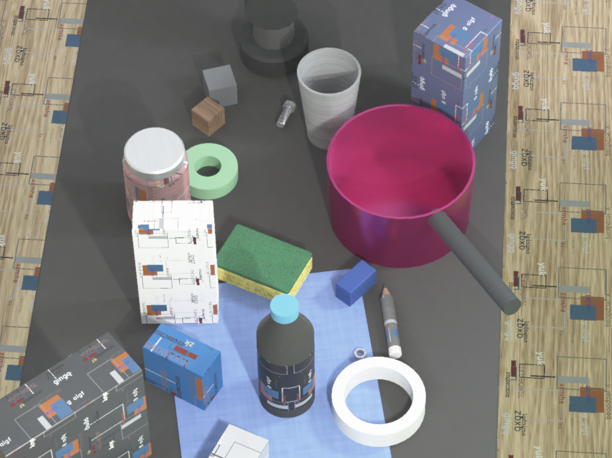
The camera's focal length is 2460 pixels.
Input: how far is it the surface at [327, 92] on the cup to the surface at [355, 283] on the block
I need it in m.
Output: 0.28 m
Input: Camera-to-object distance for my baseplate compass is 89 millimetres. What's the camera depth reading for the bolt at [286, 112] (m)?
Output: 2.96 m
